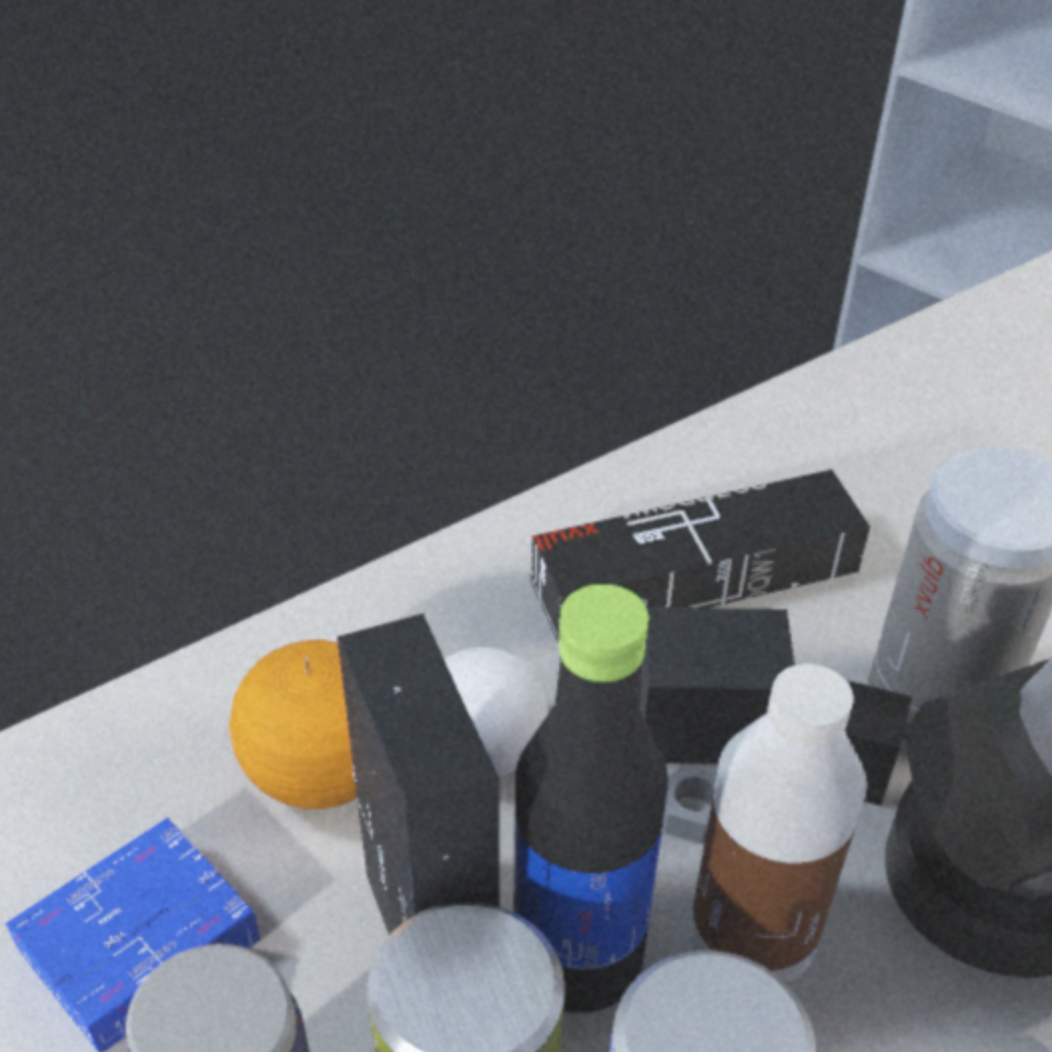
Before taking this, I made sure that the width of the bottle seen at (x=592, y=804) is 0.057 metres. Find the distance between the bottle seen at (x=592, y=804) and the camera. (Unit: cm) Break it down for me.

Real size = 5.7 cm (from the question)
Endpoints: (515, 797), (665, 801)
Size in pixels = √((665 - 515)² + (801 - 797)²) = 150 px
Focal length ≈ 1530 px
Depth = focal length · real size / size in pixels = 1530 · 5.7 / 150 = 58.1 cm
